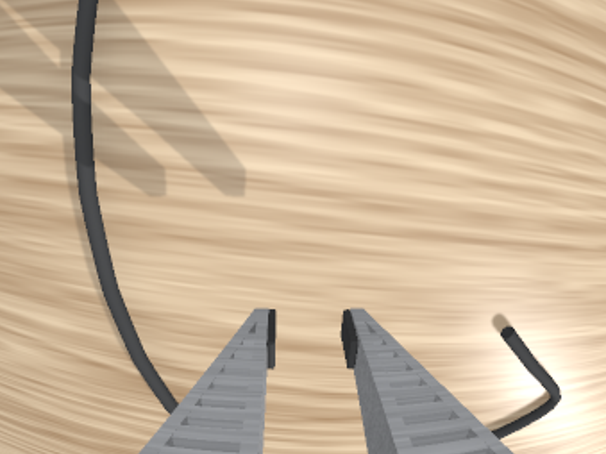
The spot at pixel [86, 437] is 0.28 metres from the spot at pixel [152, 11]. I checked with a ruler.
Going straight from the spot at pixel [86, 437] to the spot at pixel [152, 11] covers 0.28 metres.
